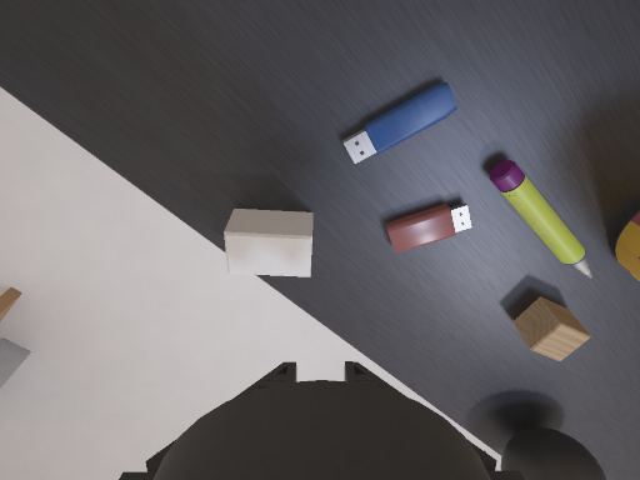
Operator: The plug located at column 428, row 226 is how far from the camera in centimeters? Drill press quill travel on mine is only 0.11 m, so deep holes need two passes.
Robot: 19.2 centimetres
